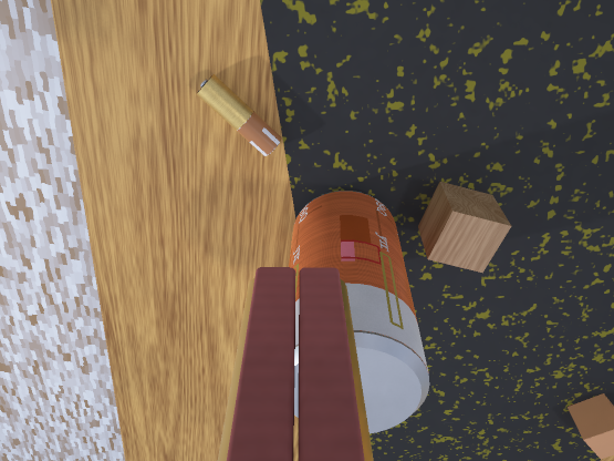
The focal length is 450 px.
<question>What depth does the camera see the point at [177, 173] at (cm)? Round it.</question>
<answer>28</answer>
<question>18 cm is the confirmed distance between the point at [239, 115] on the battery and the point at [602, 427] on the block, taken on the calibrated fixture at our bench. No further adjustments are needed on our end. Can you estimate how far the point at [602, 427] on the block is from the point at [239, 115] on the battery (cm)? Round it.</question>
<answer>18</answer>
